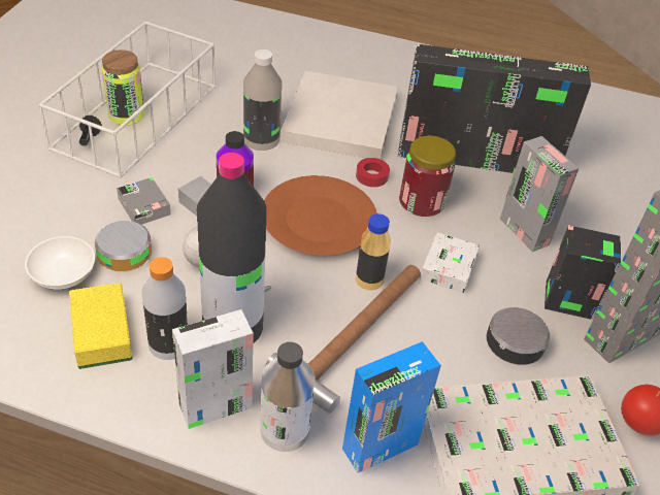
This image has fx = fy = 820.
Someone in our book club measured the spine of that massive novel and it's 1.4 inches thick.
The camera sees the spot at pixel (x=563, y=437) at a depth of 42.3 inches.
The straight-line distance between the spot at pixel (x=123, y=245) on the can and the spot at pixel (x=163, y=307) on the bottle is 8.6 inches.
